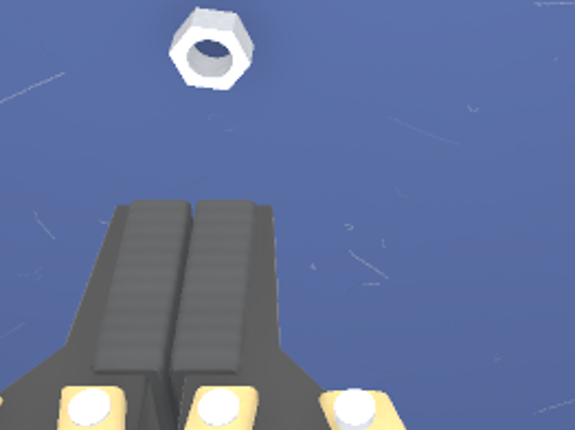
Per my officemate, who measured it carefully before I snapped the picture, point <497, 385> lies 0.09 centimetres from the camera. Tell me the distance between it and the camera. Roughly 24.1 centimetres. The 0.09 centimetres figure must have the wrong number or unit.
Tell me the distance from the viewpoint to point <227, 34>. Approx. 16.5 centimetres
